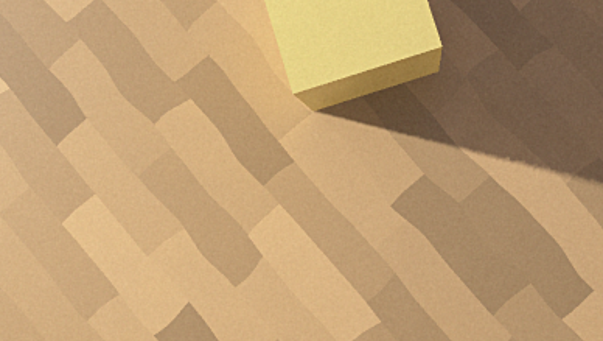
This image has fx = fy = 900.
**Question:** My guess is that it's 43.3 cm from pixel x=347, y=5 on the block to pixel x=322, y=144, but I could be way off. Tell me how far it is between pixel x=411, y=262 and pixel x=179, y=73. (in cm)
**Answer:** 10.5 cm

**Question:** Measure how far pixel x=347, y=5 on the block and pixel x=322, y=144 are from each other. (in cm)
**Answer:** 6.5 cm

